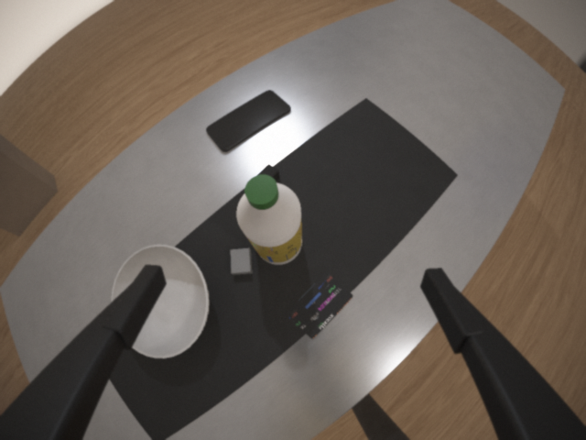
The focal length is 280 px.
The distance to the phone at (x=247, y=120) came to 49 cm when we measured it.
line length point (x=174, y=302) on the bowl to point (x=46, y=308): 32.6 cm
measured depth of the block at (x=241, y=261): 39.3 cm
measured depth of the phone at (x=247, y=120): 49 cm
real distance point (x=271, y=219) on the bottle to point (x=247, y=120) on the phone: 29.5 cm
